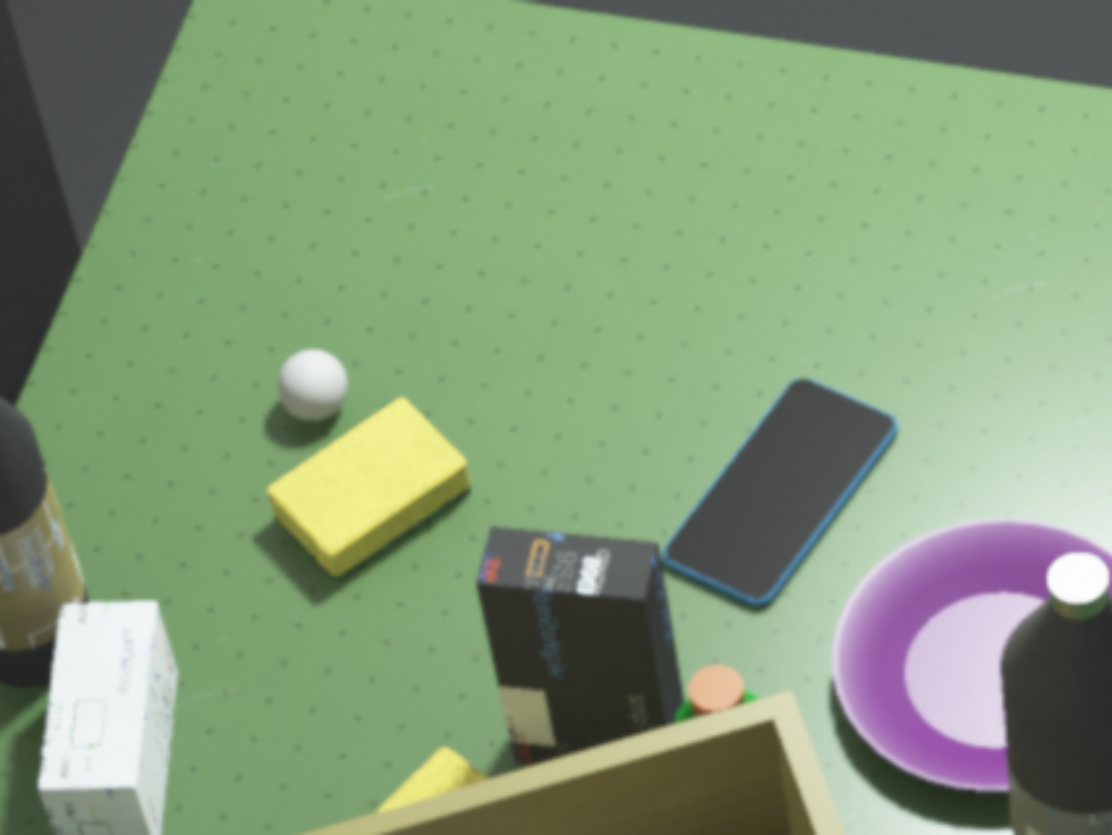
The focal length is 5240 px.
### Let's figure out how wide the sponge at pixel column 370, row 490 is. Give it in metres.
Around 0.07 m across.

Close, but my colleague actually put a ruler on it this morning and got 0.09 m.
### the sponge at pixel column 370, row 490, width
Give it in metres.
0.09 m wide.

